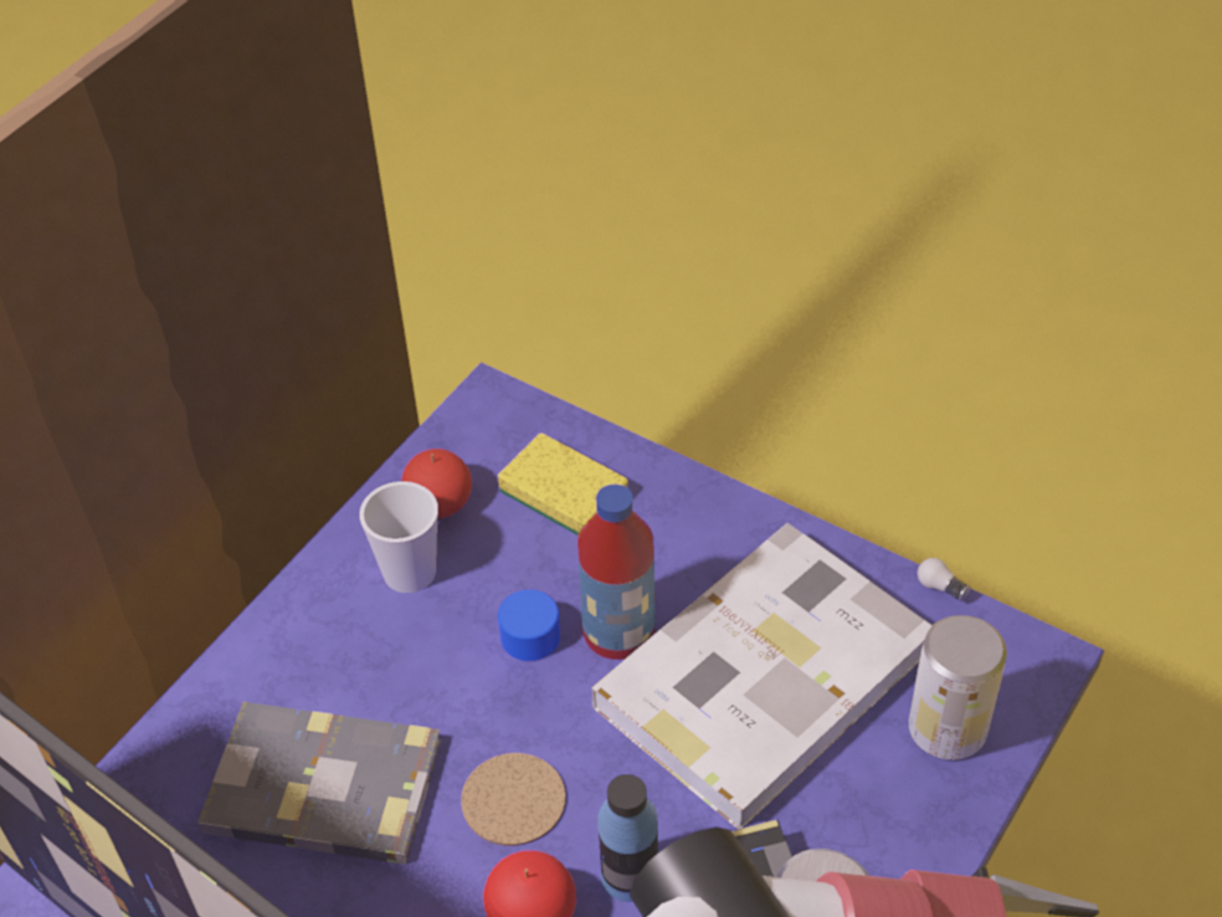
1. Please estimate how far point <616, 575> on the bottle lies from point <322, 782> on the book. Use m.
0.3 m.
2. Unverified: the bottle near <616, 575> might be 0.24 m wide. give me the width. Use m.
0.06 m.
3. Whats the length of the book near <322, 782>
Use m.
0.18 m.
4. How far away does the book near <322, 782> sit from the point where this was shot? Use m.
1.47 m.
